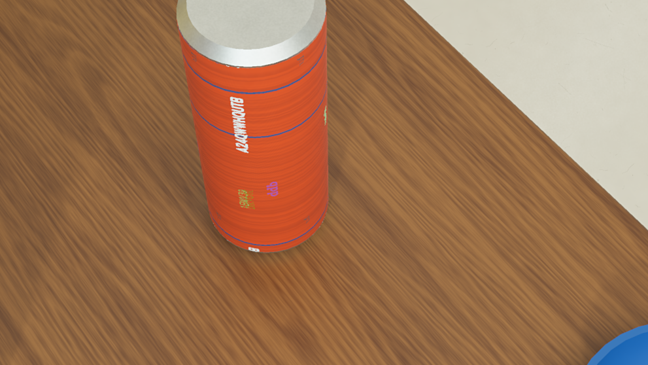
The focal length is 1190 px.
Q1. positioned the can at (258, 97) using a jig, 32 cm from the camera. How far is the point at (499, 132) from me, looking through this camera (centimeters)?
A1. 41.9 cm.

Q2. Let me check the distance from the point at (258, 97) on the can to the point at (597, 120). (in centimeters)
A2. 99.7 cm.

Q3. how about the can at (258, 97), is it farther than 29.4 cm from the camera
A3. Yes.

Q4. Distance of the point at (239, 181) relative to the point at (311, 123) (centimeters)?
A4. 3 cm.

